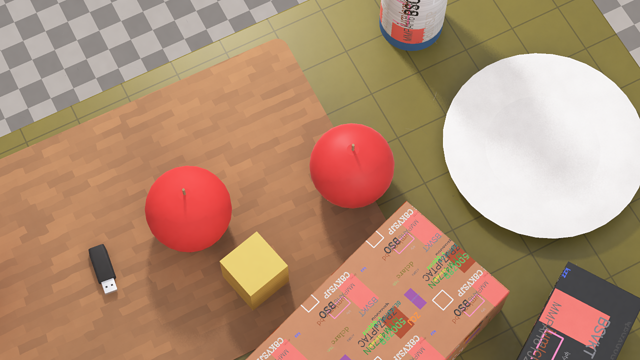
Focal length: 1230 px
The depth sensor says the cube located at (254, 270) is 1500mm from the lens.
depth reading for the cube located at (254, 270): 1500mm.
